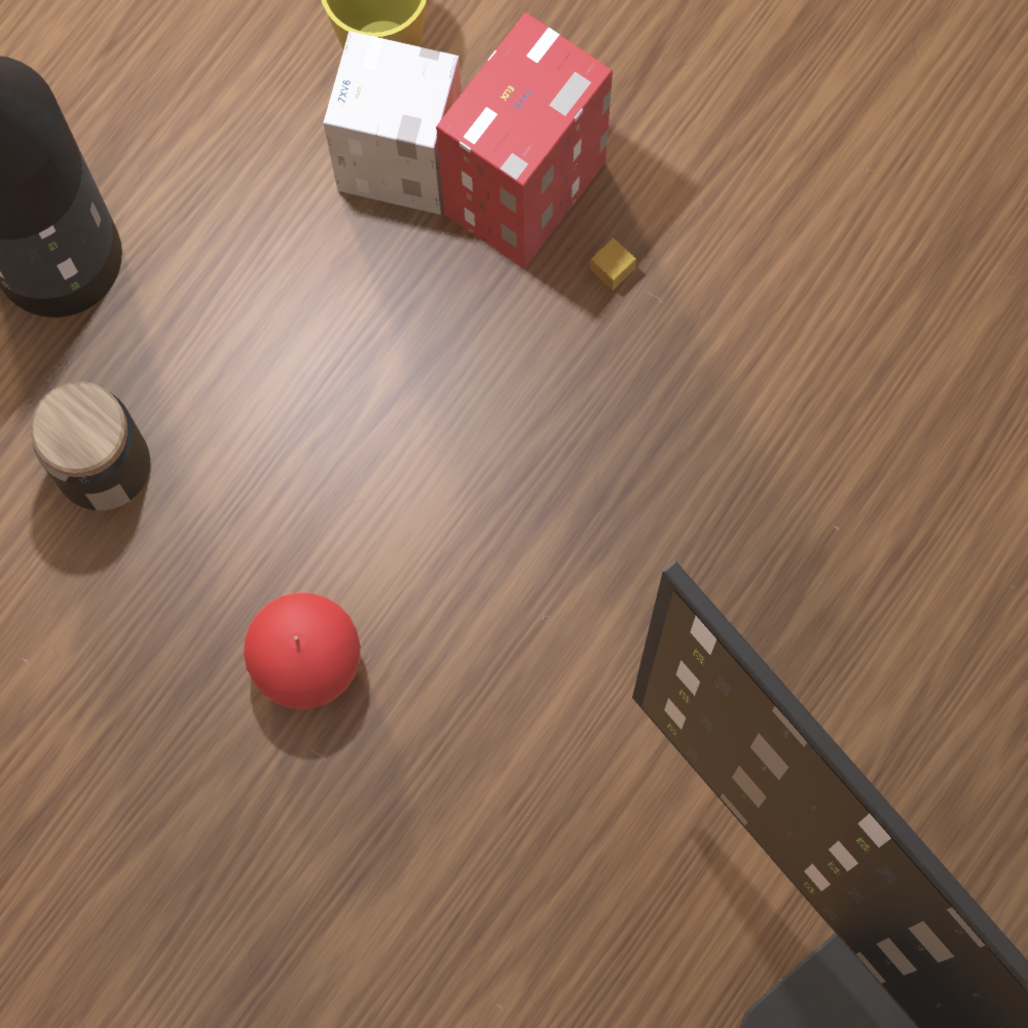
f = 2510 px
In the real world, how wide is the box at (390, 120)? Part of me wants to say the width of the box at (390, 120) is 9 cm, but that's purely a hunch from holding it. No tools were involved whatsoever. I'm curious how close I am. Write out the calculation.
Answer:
Depth ≈ 159.1 cm
Edge pixels: (328, 107), (435, 132)
Size in pixels = √((435 - 328)² + (132 - 107)²) = 110 px
Actual size = depth × size in pixels / focal length = 159.1 × 110 / 2510 = 7.0 cm
